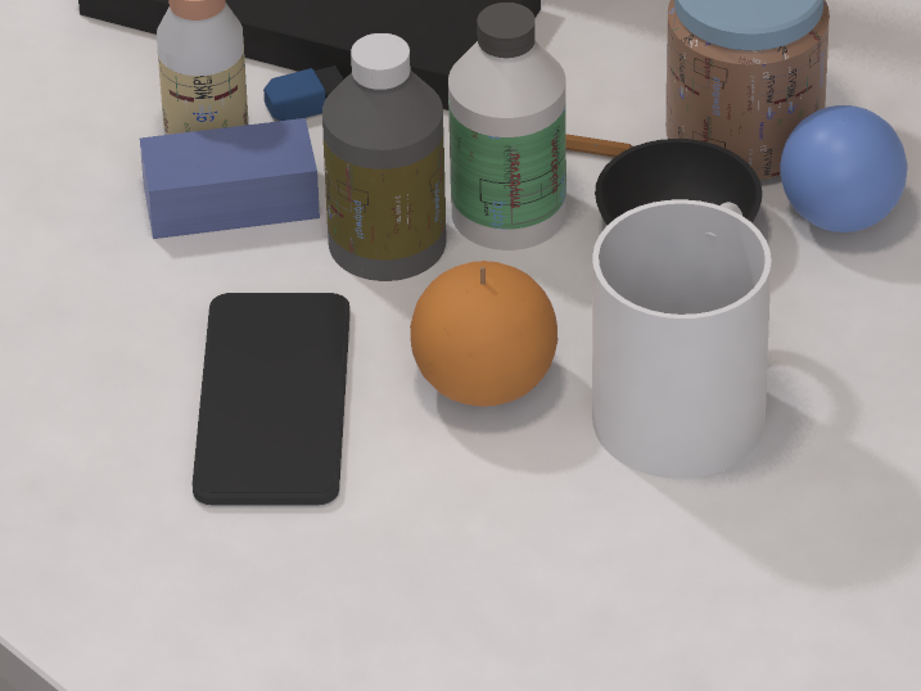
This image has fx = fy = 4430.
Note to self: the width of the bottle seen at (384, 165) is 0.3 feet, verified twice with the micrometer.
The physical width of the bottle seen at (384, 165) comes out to 0.3 feet.
